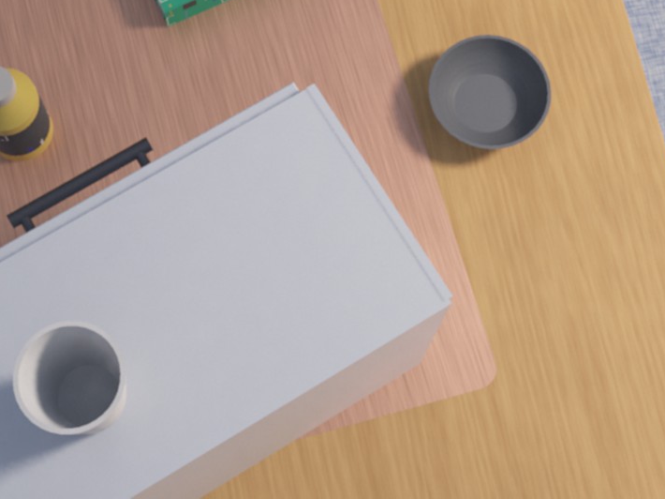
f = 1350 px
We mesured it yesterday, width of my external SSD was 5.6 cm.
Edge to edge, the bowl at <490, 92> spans 10.2 cm.
